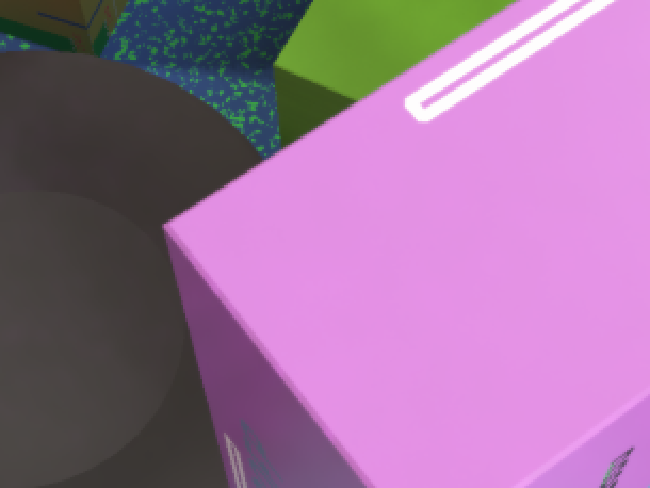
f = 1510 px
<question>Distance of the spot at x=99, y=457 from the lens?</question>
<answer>37.3 cm</answer>
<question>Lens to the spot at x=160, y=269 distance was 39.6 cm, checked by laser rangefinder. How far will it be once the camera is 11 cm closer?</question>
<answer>28.6 cm</answer>
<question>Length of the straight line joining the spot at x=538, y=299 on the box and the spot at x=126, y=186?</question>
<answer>20.3 cm</answer>
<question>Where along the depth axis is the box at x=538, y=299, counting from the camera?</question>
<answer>22 cm</answer>
